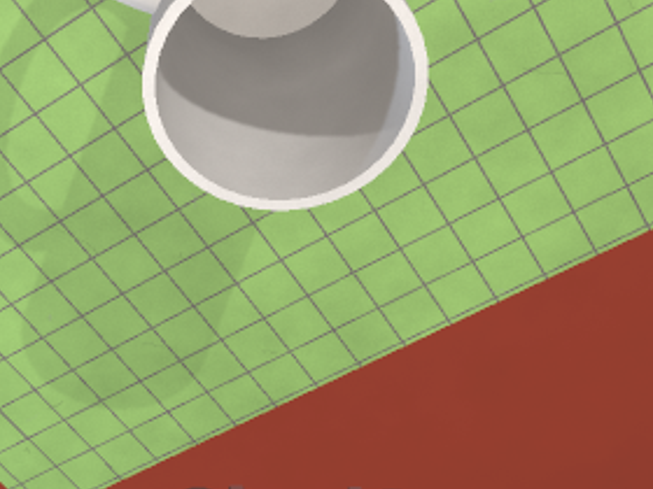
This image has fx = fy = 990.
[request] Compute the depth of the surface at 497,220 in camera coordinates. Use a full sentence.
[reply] Along the camera's viewing axis, the surface at 497,220 is 39.2 cm out.
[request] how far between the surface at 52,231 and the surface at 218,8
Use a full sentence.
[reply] Taking depth into account, the surface at 52,231 and the surface at 218,8 are 11.2 cm apart.
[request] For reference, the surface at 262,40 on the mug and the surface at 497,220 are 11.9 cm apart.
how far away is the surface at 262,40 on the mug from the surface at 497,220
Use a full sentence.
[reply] The Euclidean distance from the surface at 262,40 on the mug to the surface at 497,220 measures 11.9 cm.
